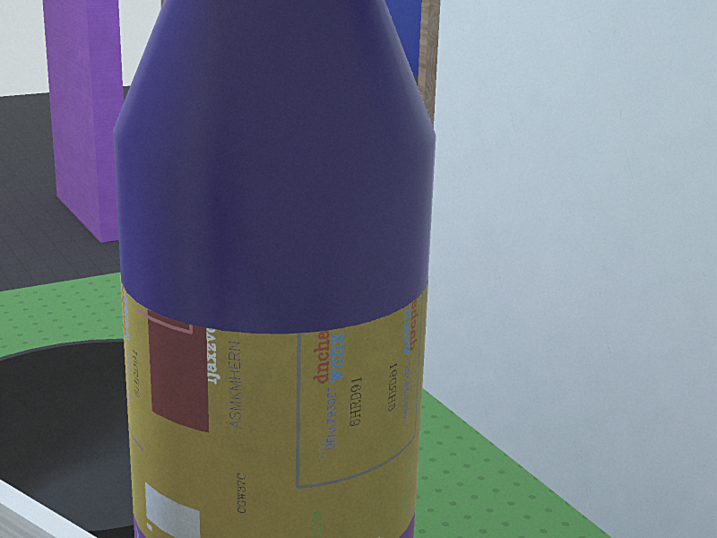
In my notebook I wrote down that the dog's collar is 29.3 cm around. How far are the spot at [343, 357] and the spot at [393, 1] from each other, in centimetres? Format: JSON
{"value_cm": 527.9}
